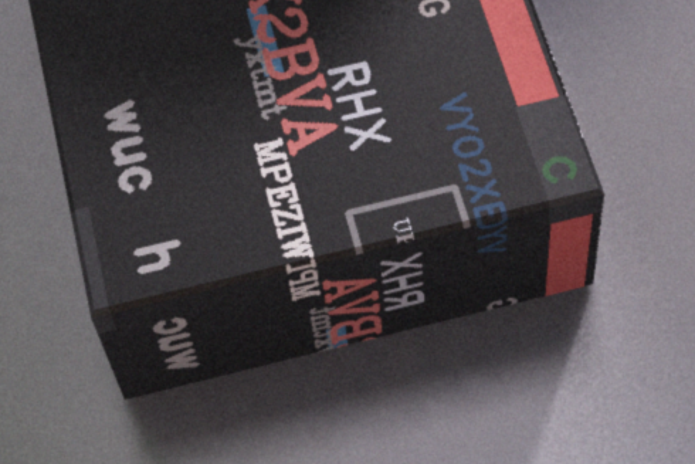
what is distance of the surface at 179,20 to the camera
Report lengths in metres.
Around 0.274 m.

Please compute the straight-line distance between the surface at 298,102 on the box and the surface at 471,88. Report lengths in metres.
About 0.026 m apart.

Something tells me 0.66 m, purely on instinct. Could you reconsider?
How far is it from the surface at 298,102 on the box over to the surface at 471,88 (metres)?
About 0.026 m.

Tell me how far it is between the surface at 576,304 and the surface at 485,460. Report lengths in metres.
That's roughly 0.031 m.

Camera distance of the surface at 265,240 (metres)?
About 0.253 m from the camera.

